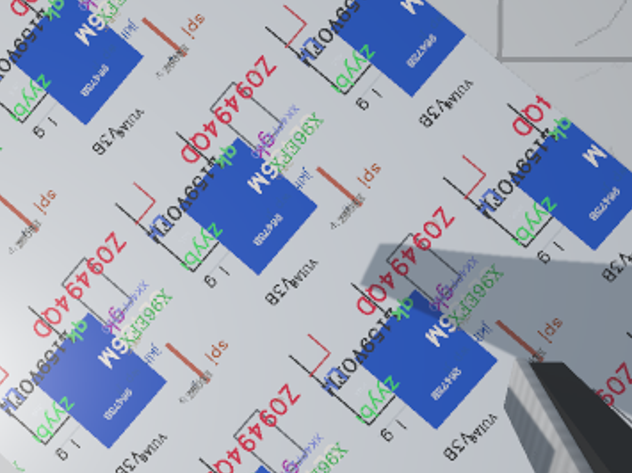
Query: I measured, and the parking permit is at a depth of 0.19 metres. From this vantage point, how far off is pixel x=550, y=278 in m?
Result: 0.189 metres
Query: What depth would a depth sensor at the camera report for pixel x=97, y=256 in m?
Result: 0.193 metres
